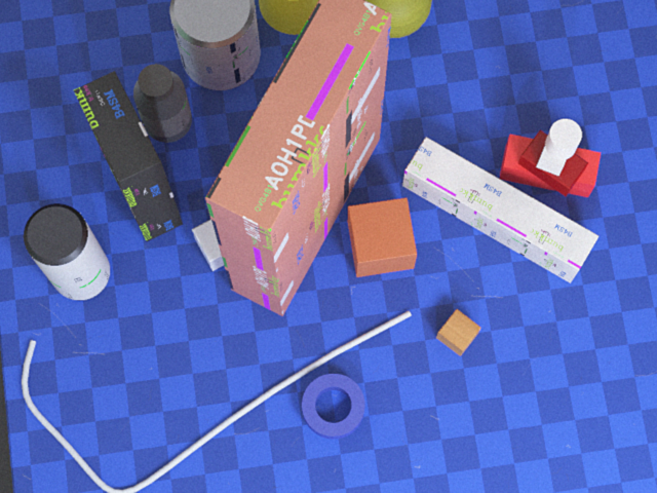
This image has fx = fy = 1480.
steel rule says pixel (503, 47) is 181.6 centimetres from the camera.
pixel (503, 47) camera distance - 181.6 centimetres
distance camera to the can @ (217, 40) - 166.5 centimetres
